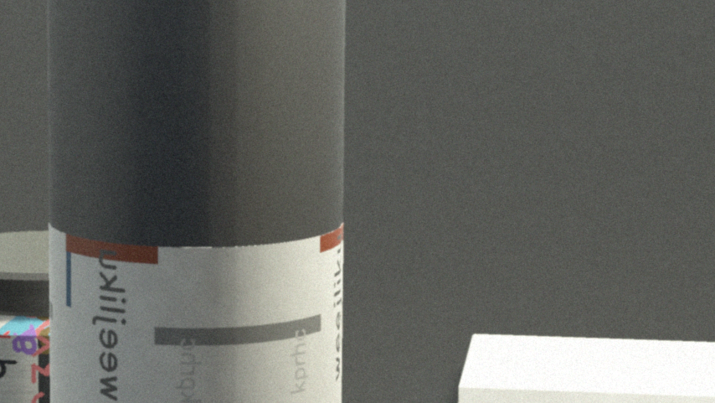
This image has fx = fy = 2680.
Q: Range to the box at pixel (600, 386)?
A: Around 46in.
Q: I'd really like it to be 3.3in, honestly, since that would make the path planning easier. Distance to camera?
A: Roughly 46in from the viewpoint.
